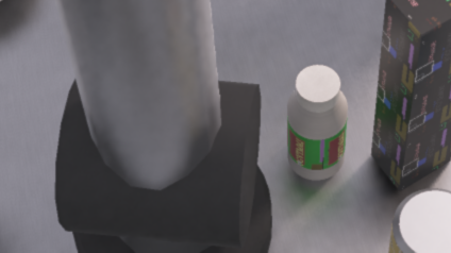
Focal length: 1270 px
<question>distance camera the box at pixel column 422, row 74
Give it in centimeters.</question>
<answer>~80 cm</answer>
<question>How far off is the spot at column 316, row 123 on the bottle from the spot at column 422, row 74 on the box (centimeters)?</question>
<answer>~10 cm</answer>
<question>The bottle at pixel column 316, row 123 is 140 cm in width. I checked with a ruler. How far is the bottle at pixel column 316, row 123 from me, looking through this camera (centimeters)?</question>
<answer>~86.4 cm</answer>
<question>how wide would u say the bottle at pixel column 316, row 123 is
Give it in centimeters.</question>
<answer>It looks closer to 4 cm, so I'd double-check that 140 cm.</answer>
